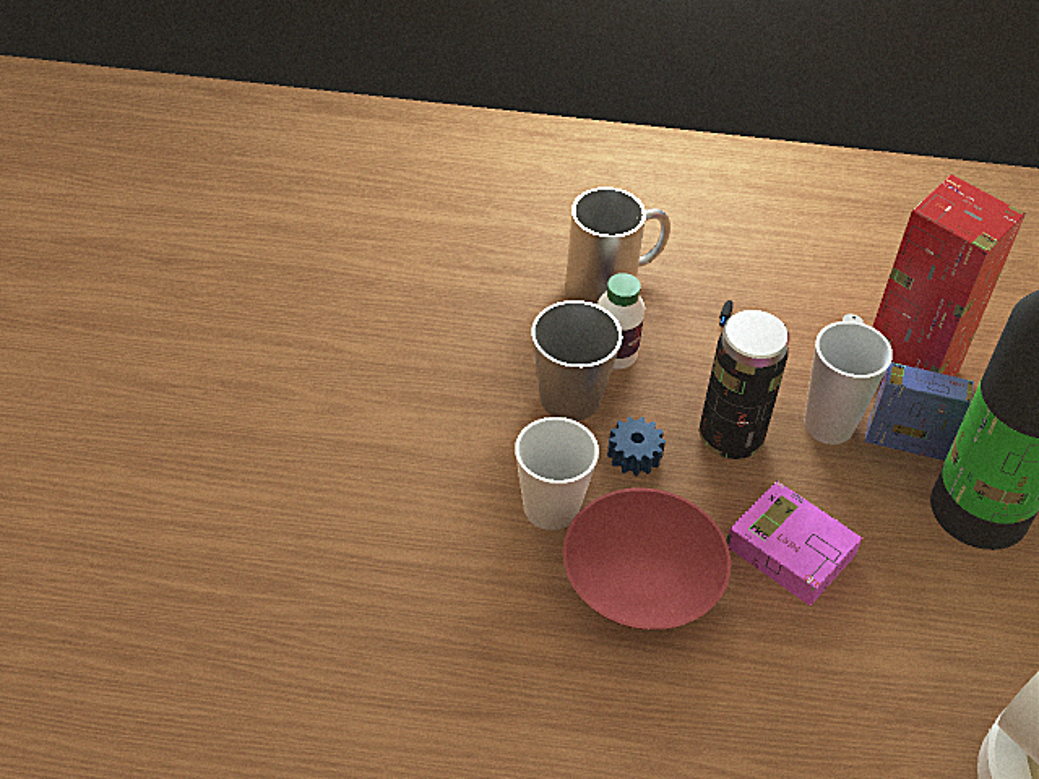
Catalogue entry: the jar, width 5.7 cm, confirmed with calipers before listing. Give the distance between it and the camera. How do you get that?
Real span = 5.7 cm (your figure)
Endpoints: (712, 376), (777, 392)
Span in pixels = sqrt((777 - 712)**2 + (392 - 376)**2) = 67 px
Focal length ~ 1380 px
Depth = focal length * real span / span in pixels = 1380 * 5.7 / 67 = 117.4 cm
